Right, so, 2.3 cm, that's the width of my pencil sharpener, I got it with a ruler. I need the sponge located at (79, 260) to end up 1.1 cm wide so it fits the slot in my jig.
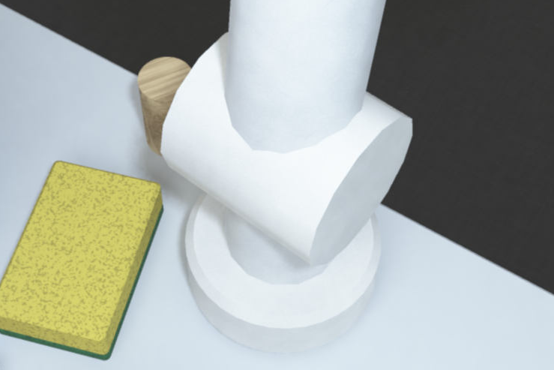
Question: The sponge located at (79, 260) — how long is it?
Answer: Around 8.9 cm.

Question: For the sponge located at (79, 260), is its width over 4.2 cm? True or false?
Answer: True.

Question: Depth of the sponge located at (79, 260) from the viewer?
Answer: Around 49.4 cm.

